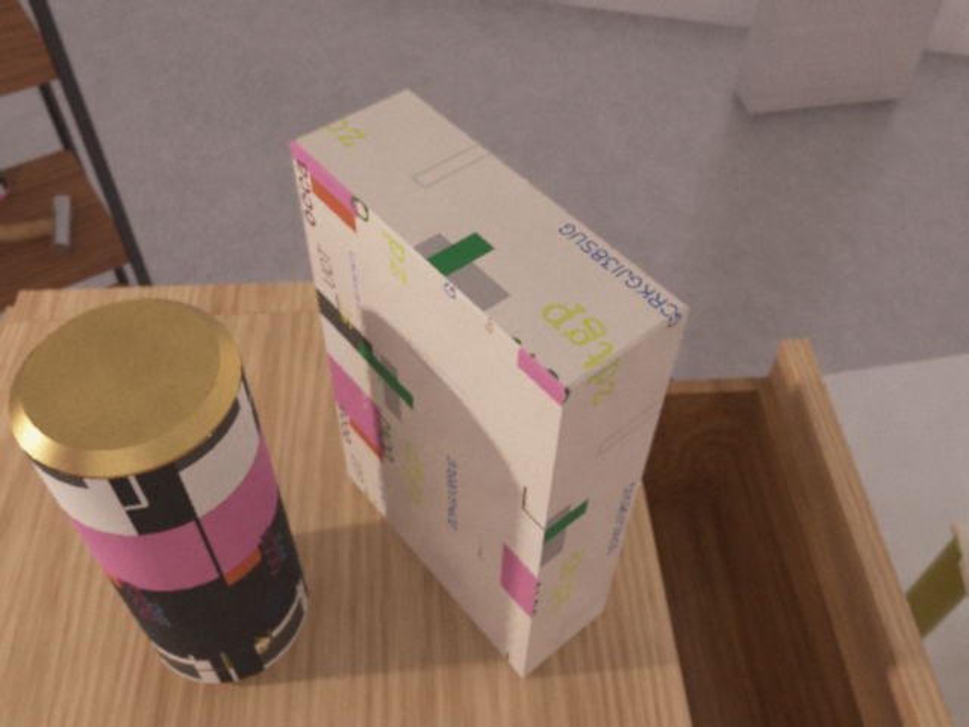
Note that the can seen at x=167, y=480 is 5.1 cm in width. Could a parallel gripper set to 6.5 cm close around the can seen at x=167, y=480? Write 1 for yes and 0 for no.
1
